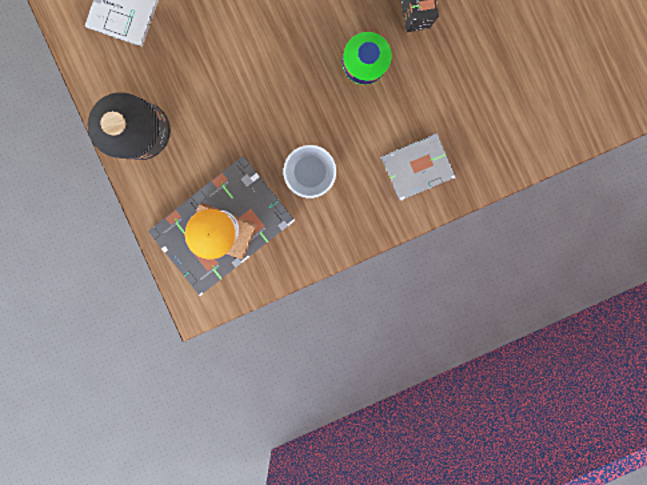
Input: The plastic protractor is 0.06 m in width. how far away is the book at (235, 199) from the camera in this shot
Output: The book at (235, 199) has a depth from the camera of 2.18 m.
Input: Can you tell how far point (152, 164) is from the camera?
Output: The camera sees point (152, 164) at a depth of 2.2 m.
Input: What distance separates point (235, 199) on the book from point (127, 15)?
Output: The vector from point (235, 199) on the book to point (127, 15) has a length of 0.31 m.
